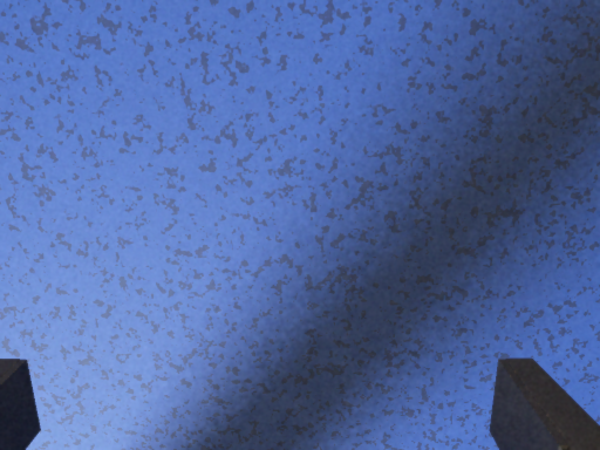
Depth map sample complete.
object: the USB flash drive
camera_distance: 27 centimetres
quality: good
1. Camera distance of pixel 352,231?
21.1 centimetres.
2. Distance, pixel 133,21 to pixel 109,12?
1 centimetre.
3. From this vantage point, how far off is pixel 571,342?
22.6 centimetres.
